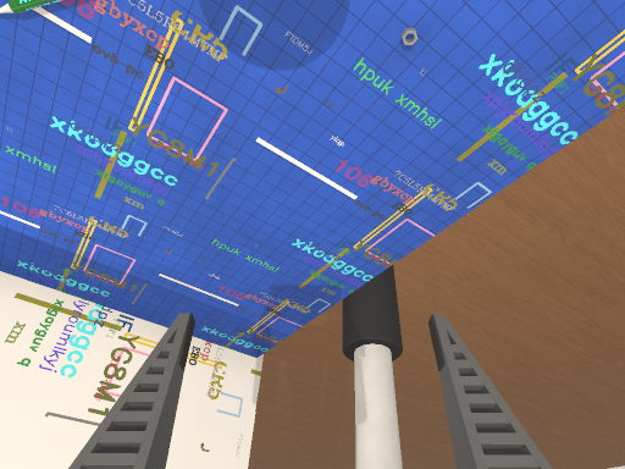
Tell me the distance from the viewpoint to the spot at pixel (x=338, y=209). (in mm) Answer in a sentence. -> In camera coordinates, the spot at pixel (x=338, y=209) has a depth of 406 mm.
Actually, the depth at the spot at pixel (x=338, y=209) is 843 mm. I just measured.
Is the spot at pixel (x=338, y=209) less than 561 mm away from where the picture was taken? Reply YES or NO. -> NO.
